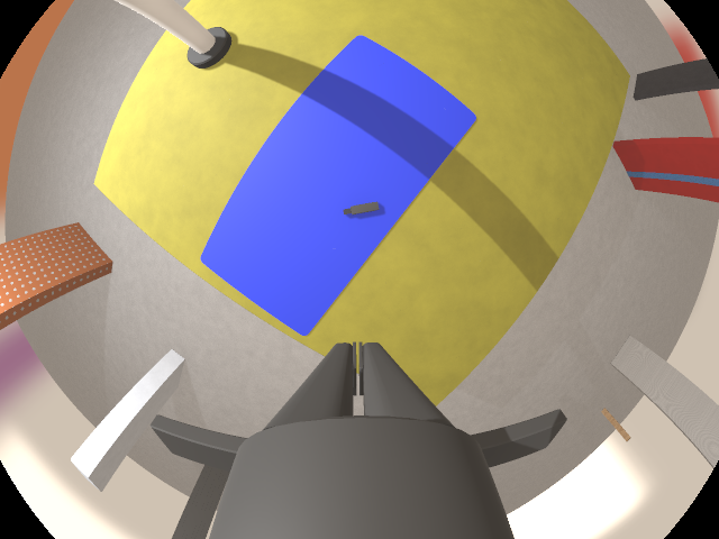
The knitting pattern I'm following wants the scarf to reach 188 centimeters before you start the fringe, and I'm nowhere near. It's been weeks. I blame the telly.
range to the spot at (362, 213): 38 centimeters
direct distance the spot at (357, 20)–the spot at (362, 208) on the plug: 35 centimeters
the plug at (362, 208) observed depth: 37 centimeters
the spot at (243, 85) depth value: 32 centimeters
